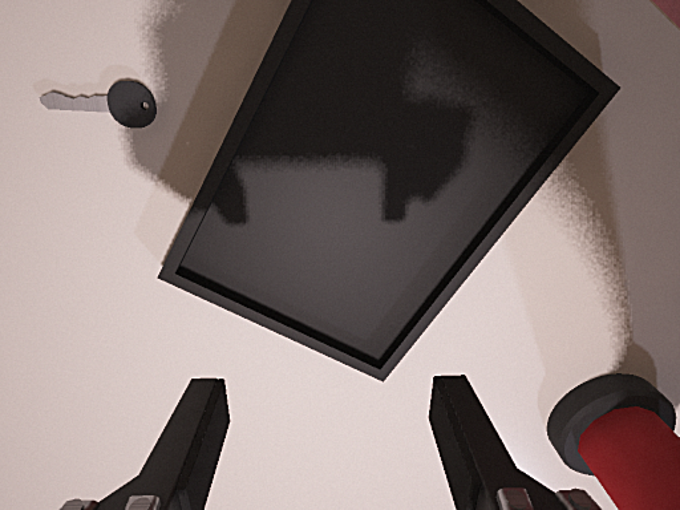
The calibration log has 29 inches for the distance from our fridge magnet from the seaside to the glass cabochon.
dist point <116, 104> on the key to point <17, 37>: 2 inches
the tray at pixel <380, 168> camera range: 8.8 inches
